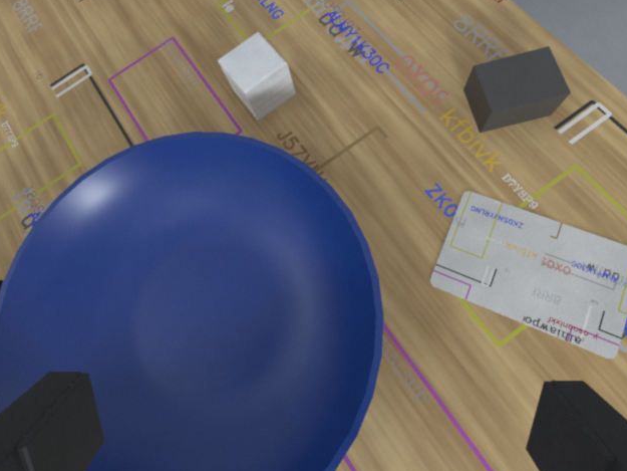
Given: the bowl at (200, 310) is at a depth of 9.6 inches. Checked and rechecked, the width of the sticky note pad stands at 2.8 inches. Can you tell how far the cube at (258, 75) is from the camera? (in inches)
9.8 inches
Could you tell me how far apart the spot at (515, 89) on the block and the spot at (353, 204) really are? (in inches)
5 inches
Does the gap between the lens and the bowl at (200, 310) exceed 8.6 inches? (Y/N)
Y
